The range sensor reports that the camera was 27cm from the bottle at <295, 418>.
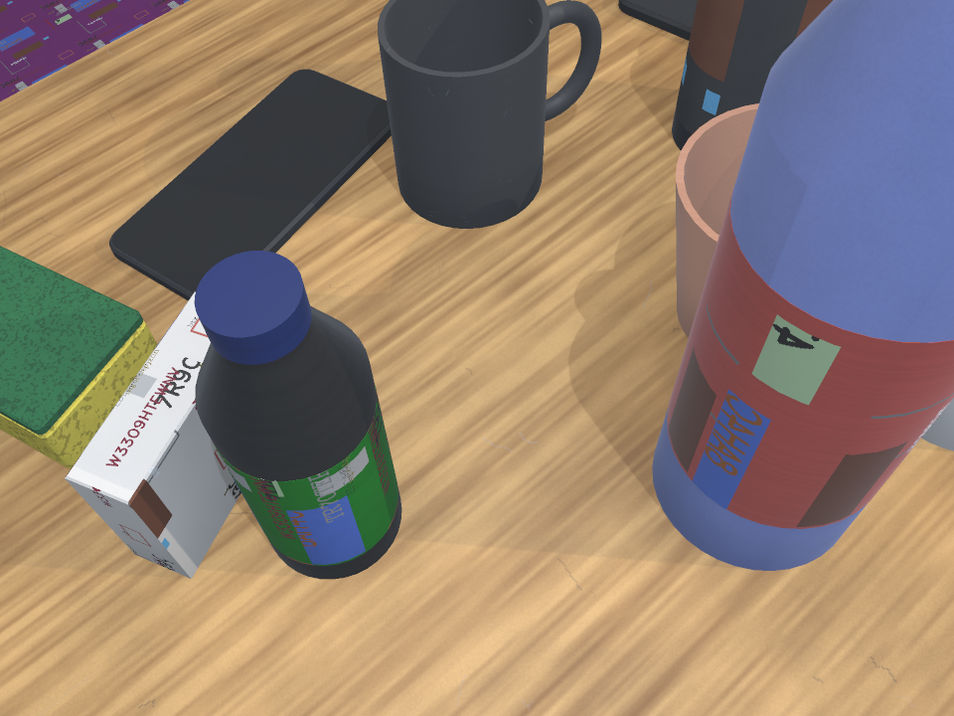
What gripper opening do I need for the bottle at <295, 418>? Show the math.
Depth = 27.0 cm (from the question)
Opposite edges: (220, 455), (371, 372)
Span in pixels = √((371 - 220)² + (455 - 372)²) = 172 px
Focal length ≈ 880 px
True span = depth · span in pixels / focal length = 27.0 · 172 / 880 = 5.3 cm
